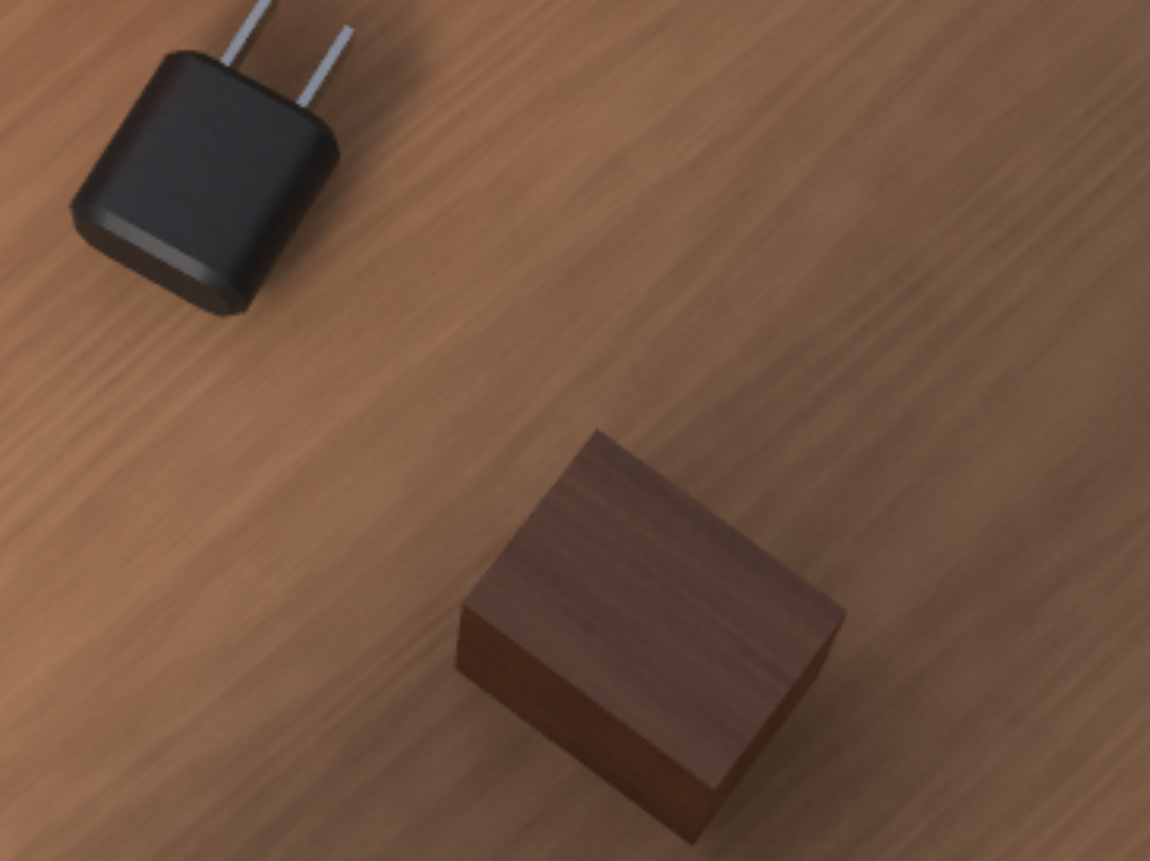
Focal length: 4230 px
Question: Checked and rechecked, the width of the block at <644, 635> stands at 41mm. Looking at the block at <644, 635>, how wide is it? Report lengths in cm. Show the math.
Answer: True size = 4.1 cm (as stated)
No estimate is needed, so the answer is 4.1 cm.
